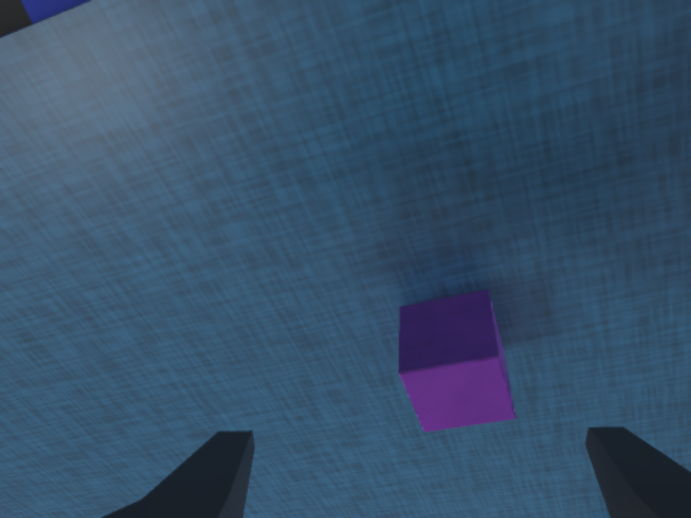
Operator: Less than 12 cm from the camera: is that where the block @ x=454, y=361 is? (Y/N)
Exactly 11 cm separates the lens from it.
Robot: Y
